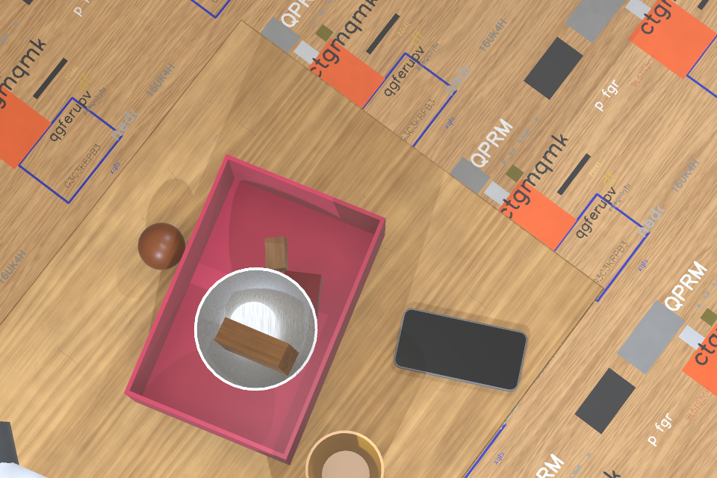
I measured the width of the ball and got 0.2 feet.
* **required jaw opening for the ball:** 0.2 feet
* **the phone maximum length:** 0.6 feet
